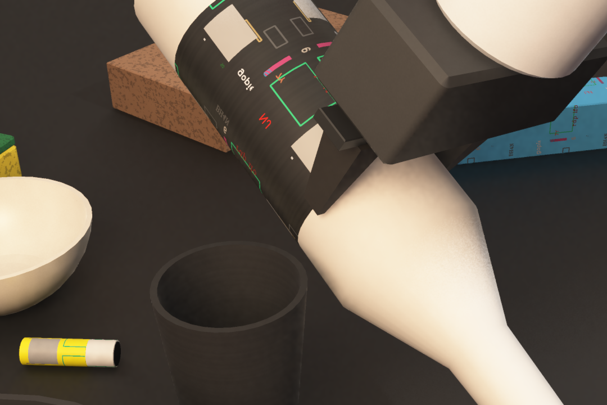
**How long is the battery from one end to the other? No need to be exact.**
That's around 5 cm.

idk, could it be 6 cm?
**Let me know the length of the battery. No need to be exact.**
5 cm or so.

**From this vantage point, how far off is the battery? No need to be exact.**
That's 54 cm.

